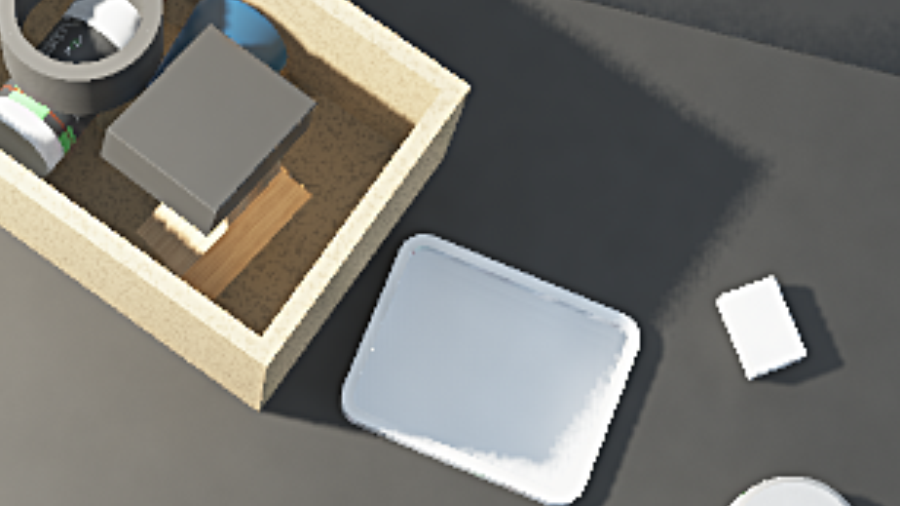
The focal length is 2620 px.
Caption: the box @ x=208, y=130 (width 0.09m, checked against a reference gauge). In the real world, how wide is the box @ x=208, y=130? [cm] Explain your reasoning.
Physical size = 9.0 cm (as stated)
No estimate is needed, so the answer is 9.0 cm.
